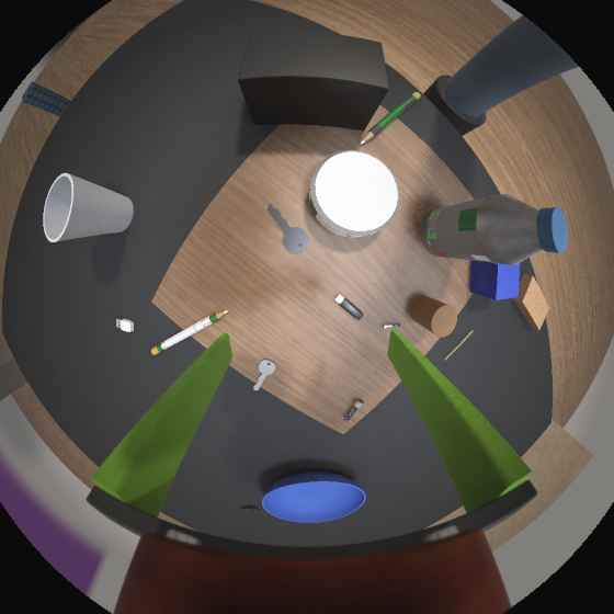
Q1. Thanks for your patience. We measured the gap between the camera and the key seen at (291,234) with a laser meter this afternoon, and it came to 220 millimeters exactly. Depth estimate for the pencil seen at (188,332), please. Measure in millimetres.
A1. roughly 236 millimeters

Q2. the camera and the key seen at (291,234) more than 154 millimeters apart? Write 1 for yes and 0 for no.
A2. 1

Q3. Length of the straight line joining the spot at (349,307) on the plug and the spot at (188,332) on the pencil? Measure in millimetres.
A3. roughly 184 millimeters

